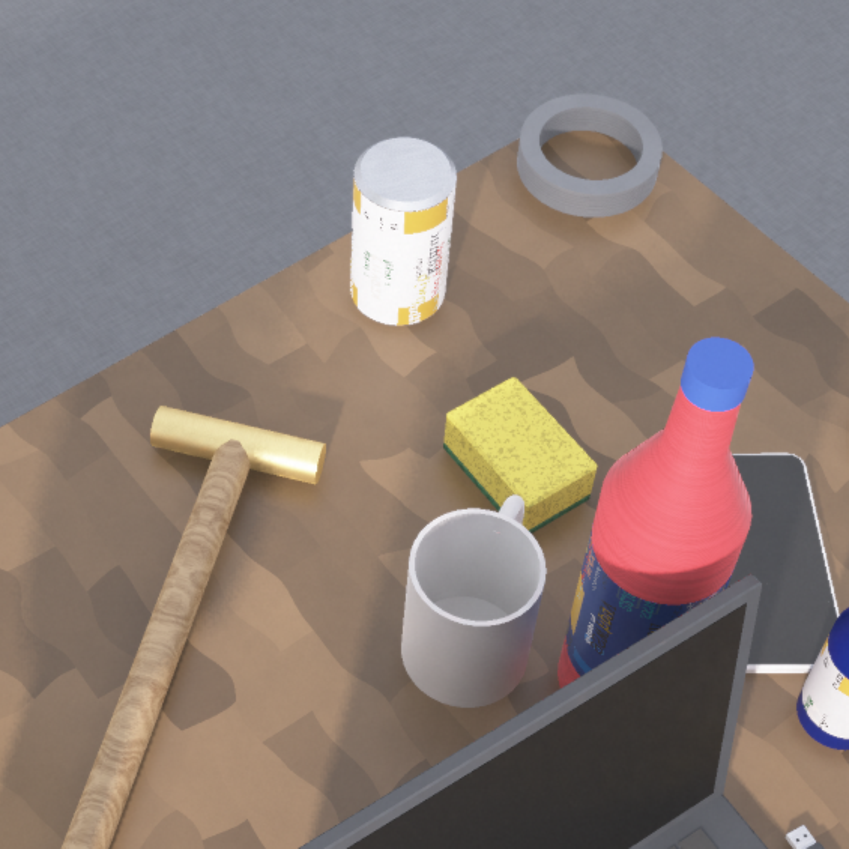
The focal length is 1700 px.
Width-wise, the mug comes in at 7.3 cm.
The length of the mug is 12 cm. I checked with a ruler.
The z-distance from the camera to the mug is 104.1 cm.
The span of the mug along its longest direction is 12 cm.
